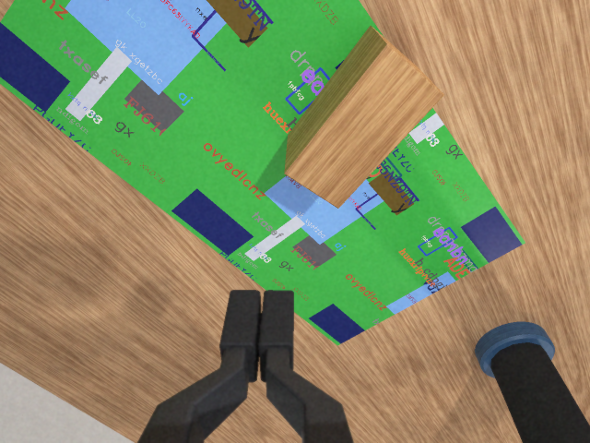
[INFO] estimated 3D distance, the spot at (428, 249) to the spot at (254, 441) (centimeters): 44.9
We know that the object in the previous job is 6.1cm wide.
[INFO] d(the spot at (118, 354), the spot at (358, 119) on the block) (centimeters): 44.3
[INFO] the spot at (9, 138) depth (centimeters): 34.9
